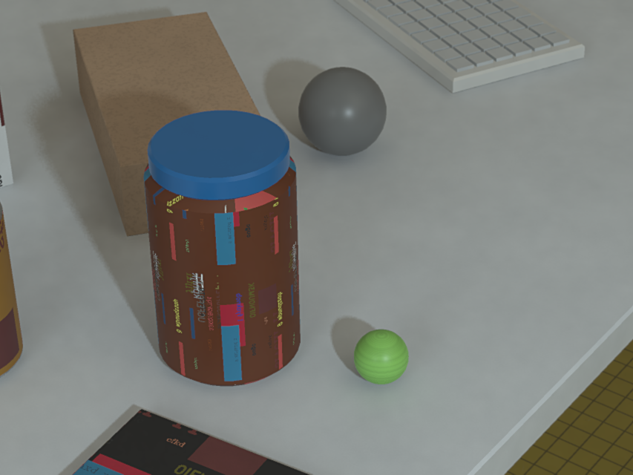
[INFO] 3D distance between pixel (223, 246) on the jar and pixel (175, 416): 114 mm.
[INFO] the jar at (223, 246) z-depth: 878 mm.
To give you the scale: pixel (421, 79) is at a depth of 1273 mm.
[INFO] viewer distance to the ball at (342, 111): 1127 mm.
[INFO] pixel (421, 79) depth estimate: 1273 mm.
